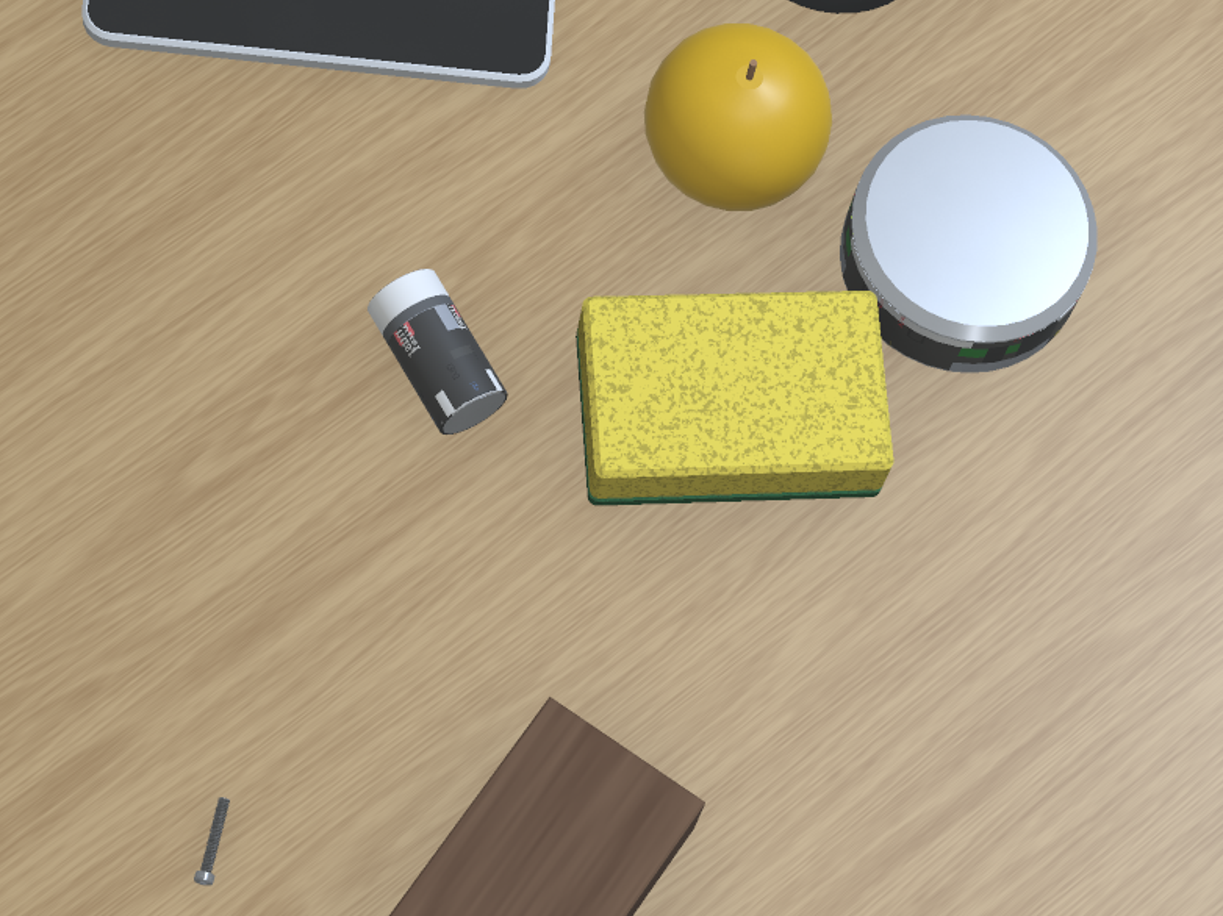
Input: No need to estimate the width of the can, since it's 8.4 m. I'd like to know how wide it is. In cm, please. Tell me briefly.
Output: I think there's been a mix-up: it looks like 8.4 cm, not 8.4 m.
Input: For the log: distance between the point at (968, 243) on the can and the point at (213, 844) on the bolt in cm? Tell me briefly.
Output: I get 32.2 cm.
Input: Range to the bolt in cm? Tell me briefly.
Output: Approximately 110.9 cm.
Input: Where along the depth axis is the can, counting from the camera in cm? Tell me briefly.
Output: Roughly 118.4 cm from the viewpoint.
